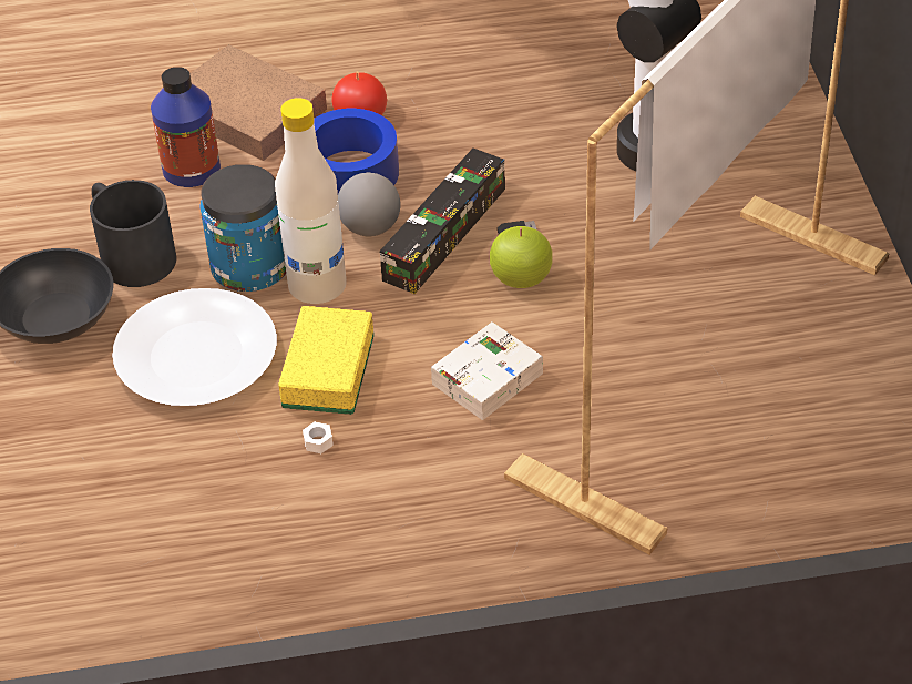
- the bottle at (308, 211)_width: 6cm
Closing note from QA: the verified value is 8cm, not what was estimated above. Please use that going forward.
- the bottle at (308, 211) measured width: 8cm
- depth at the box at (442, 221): 273cm
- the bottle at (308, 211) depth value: 258cm
